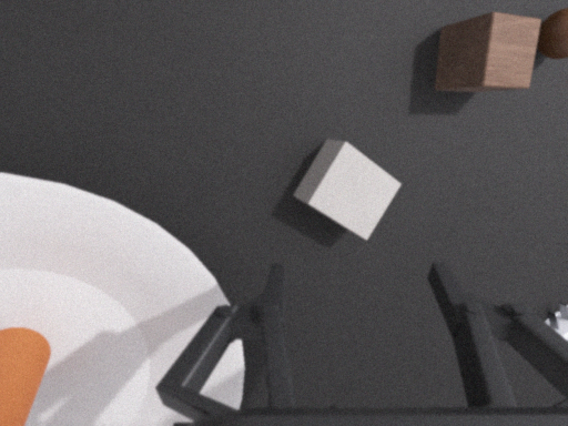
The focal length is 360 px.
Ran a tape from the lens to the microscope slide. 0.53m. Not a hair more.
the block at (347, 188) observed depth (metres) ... 0.176
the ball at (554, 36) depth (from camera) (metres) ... 0.203
